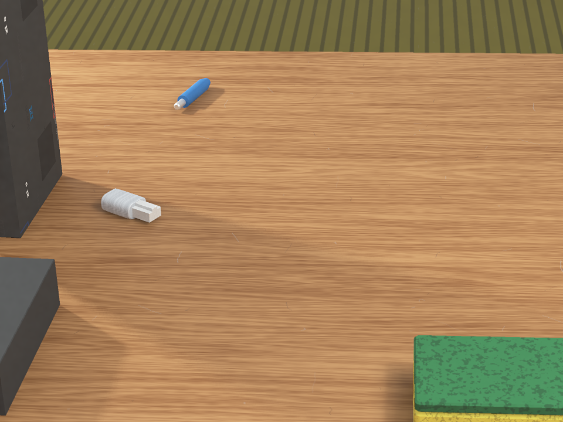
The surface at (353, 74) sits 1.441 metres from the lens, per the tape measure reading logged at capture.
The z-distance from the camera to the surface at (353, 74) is 1.441 metres.
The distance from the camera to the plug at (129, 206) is 1.168 metres.
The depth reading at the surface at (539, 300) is 1.046 metres.
